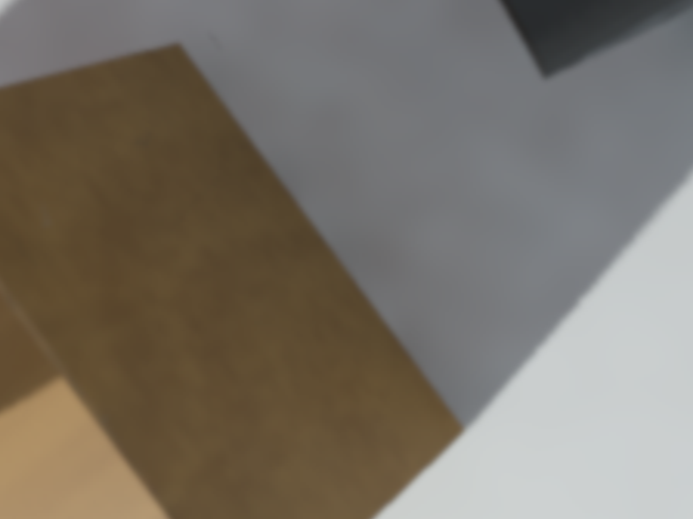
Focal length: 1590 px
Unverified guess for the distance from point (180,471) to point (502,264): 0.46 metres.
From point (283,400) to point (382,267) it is 0.023 metres.
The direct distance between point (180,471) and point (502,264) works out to 0.04 metres.
